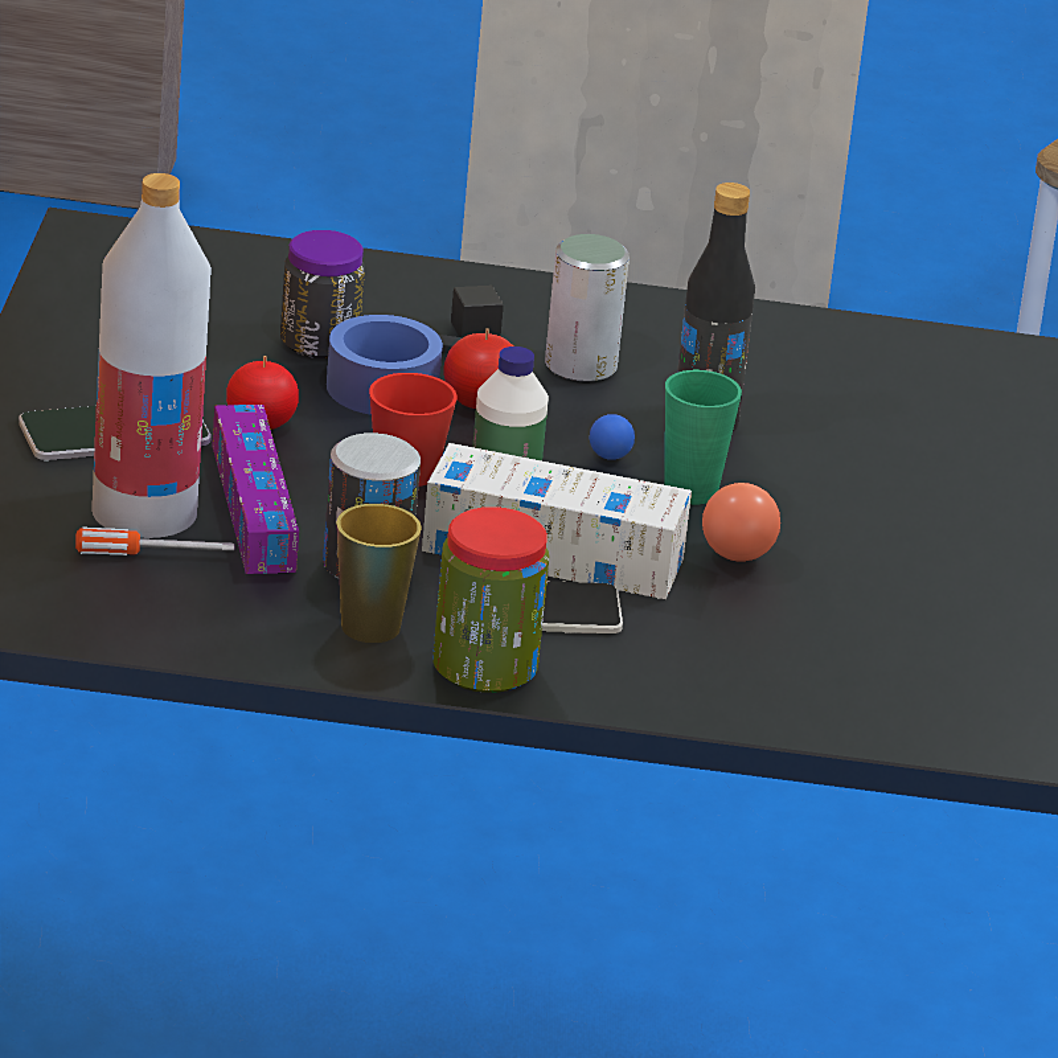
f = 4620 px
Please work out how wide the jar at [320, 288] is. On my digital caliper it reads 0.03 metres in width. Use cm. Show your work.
True size = 3.0 cm (given)
There's nothing to calculate: the width is 3.0 cm.
